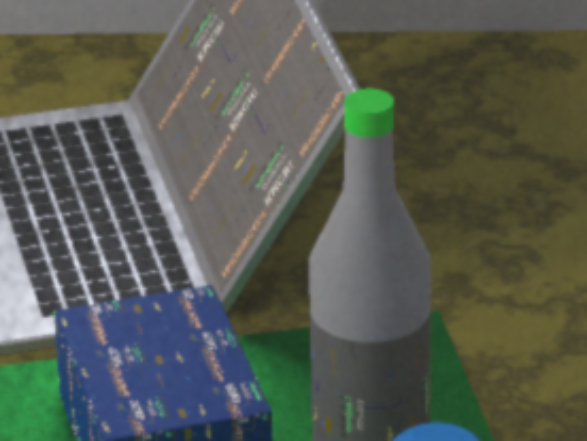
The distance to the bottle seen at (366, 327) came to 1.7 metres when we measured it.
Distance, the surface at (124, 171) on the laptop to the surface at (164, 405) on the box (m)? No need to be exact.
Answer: 0.3 metres
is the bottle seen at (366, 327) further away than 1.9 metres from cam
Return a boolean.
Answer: false
